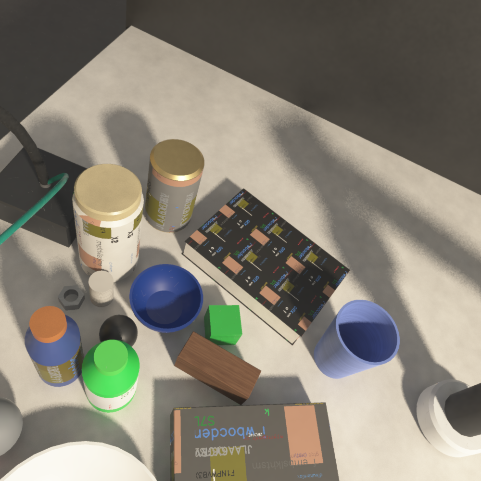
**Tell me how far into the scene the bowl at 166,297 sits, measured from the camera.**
about 0.571 m

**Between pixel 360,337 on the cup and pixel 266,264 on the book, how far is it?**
about 0.15 m

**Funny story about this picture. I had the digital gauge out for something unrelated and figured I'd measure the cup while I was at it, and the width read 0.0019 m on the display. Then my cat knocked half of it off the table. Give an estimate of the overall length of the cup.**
about 0.107 m

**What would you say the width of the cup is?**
Roughly 0.073 m. The 0.0019 m figure must have the wrong number or unit.

